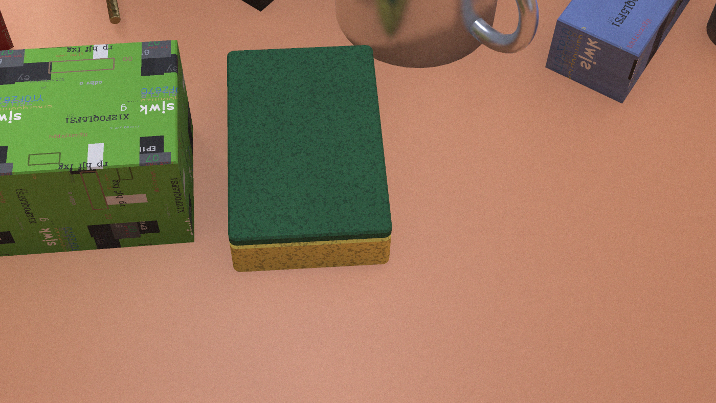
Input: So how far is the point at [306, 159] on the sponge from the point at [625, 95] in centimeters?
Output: roughly 17.9 centimeters
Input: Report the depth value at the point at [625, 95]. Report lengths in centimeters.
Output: roughly 55.3 centimeters
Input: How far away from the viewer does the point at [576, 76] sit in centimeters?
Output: roughly 56.1 centimeters
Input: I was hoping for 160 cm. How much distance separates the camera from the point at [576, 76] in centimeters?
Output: roughly 56.1 centimeters
